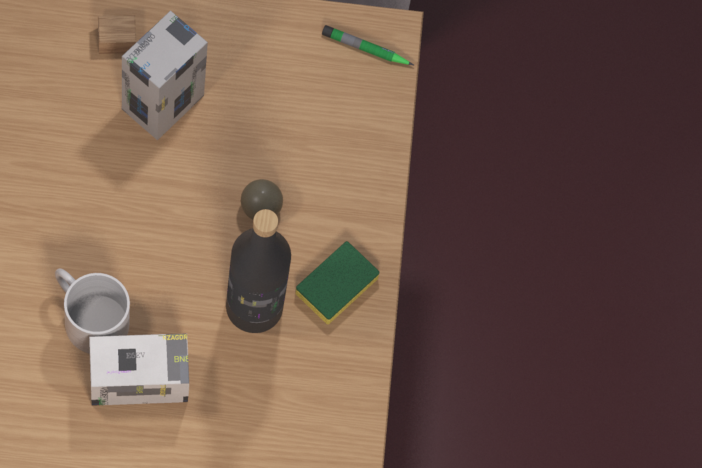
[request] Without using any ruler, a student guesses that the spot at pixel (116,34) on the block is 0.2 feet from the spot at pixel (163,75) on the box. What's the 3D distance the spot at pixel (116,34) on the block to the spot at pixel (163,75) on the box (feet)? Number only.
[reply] 0.6
